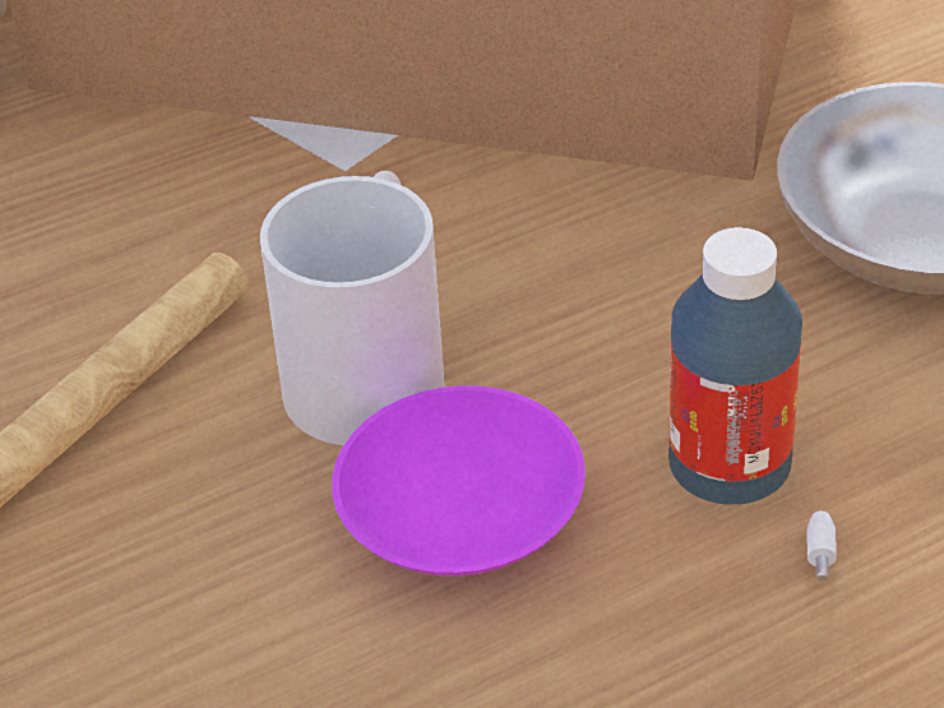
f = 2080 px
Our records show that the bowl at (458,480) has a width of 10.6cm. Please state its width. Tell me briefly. The bowl at (458,480) measures 10.6cm across.
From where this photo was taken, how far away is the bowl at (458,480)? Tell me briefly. Relative to the camera, the bowl at (458,480) sits at a depth of 91.1cm.
